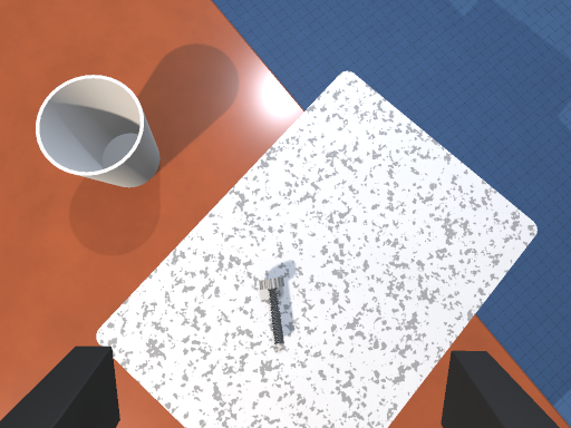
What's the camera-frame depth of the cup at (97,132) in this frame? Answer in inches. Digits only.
15.4
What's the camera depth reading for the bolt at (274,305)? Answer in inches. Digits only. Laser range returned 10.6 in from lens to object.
10.6
